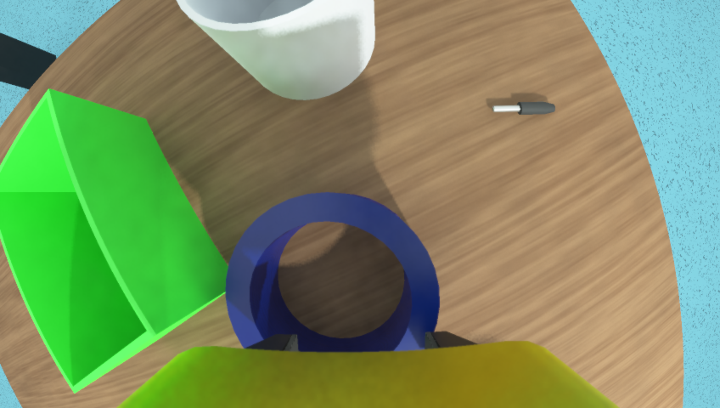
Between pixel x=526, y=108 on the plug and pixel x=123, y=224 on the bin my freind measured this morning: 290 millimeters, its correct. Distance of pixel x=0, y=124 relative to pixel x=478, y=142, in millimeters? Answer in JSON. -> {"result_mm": 3112}
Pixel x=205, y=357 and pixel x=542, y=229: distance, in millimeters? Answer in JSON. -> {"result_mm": 249}
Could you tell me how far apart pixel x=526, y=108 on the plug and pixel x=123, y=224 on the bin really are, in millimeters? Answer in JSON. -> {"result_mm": 290}
